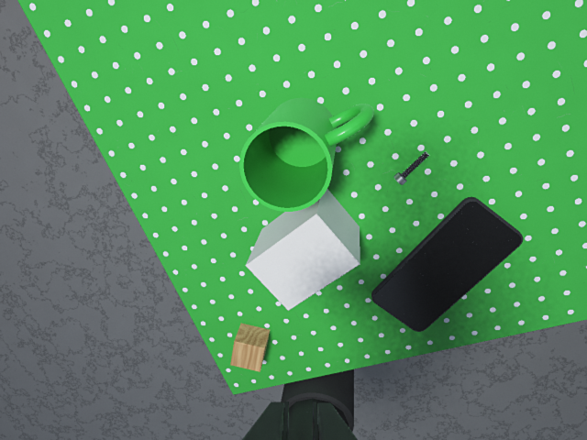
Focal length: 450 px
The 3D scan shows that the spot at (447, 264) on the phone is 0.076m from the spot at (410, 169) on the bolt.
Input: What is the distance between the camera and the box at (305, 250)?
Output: 0.27m
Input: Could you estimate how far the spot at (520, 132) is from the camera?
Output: 0.282m
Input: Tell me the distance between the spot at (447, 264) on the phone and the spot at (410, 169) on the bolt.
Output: 0.076m
